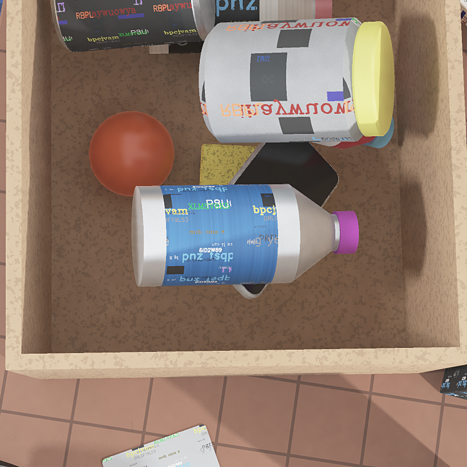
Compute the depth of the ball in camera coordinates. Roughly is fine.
1.07 meters.
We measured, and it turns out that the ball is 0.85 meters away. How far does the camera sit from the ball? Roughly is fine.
0.85 meters.
